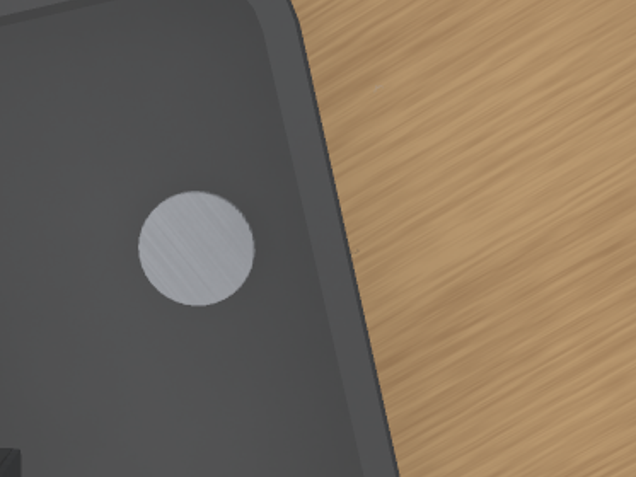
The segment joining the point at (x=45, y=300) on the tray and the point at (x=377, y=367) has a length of 6.7 cm.
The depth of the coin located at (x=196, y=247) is 19.5 cm.
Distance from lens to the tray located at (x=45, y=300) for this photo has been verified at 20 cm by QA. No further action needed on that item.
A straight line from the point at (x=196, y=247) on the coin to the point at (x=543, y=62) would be 7.5 cm long.
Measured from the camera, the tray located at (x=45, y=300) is 20 cm away.
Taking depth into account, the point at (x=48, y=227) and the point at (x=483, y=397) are 9.3 cm apart.
